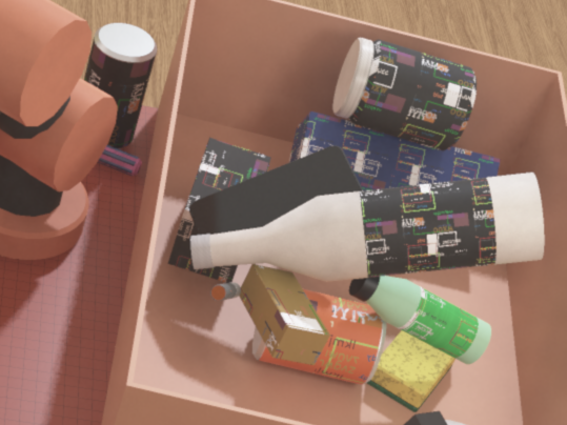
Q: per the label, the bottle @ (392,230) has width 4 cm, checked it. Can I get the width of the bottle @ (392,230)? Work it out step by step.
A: Actual size: about 4.0 cm (from the question)
No estimate is needed, so the answer is 4.0 cm.
